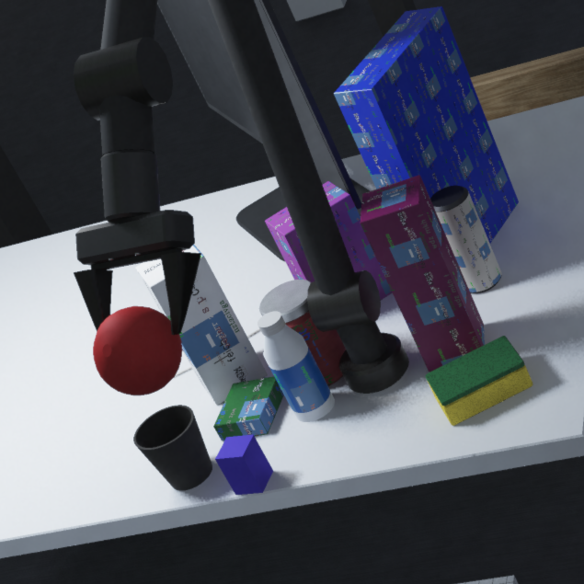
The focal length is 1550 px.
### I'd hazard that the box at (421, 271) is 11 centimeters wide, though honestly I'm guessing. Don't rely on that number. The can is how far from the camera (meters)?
1.89m.

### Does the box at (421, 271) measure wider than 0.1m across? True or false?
False.

